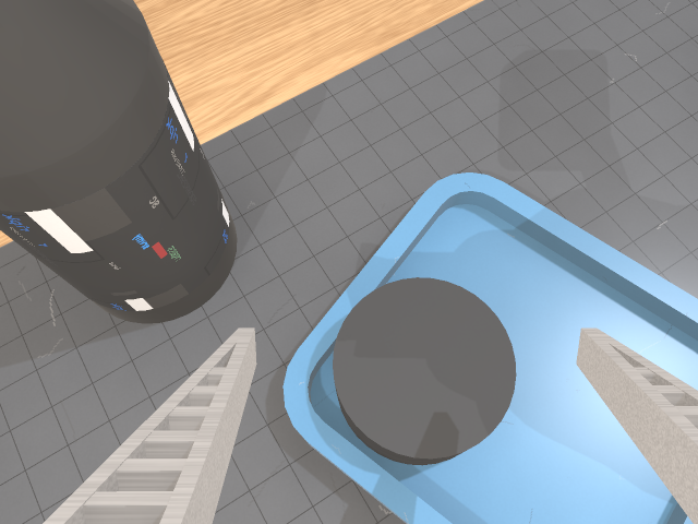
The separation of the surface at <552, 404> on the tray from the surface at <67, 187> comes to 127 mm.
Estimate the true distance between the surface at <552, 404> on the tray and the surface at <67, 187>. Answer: Measured in 3D, the distance from the surface at <552, 404> on the tray to the surface at <67, 187> is 127 mm.
